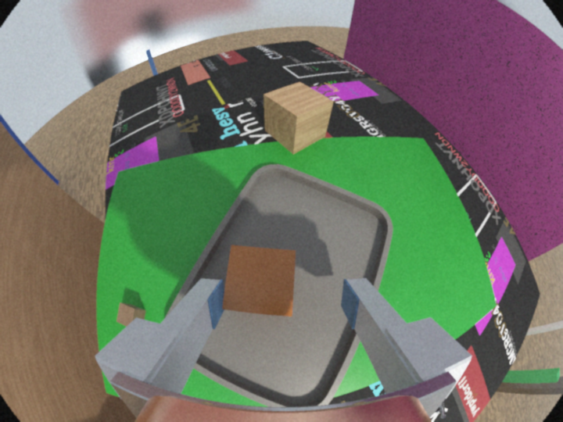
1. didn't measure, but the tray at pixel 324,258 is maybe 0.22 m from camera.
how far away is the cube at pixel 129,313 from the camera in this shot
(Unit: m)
0.122 m
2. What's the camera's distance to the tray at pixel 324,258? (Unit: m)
0.167 m
